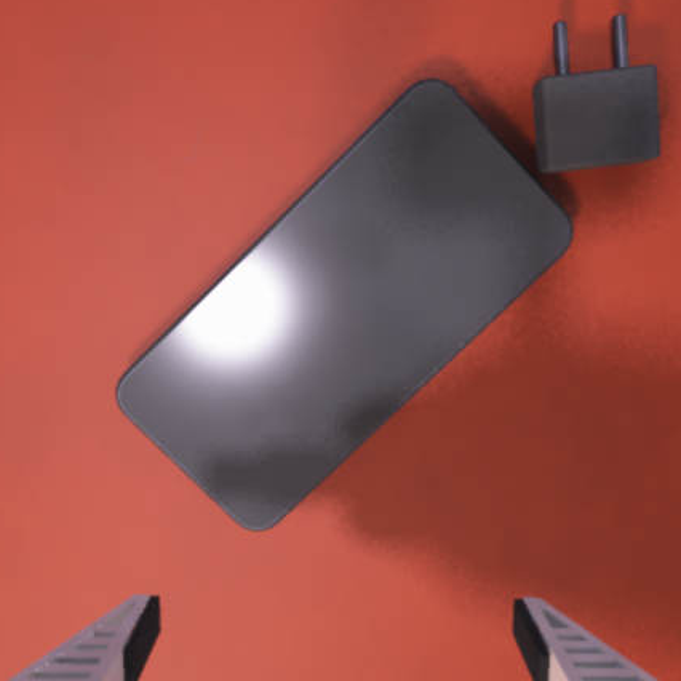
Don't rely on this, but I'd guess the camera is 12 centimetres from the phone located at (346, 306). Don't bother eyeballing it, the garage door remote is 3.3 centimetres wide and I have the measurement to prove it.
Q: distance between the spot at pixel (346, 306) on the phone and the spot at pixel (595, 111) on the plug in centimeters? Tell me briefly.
Close to 10 centimetres.

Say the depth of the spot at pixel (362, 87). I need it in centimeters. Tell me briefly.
The camera is 23.3 centimetres from the spot at pixel (362, 87).

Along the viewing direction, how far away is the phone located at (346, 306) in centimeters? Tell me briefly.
23.4 centimetres from the camera.

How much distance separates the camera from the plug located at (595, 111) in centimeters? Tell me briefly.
It's roughly 22.1 centimetres from the lens.

